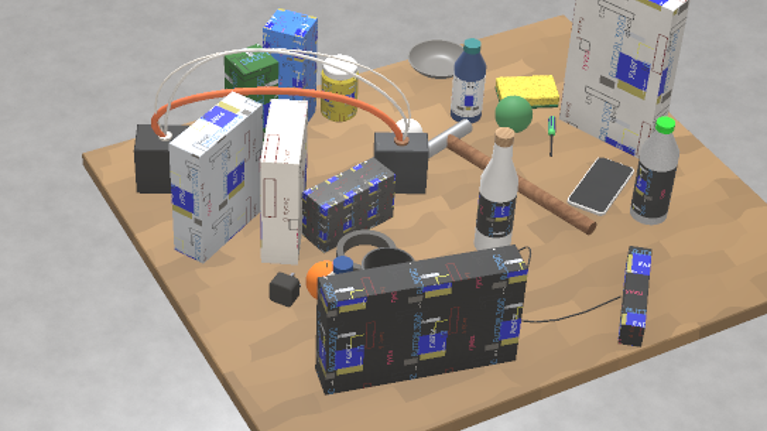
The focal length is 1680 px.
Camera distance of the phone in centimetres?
286 cm

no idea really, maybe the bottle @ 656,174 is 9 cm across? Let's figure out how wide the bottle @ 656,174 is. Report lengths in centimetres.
6 cm

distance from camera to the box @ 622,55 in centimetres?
283 cm

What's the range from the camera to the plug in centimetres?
261 cm

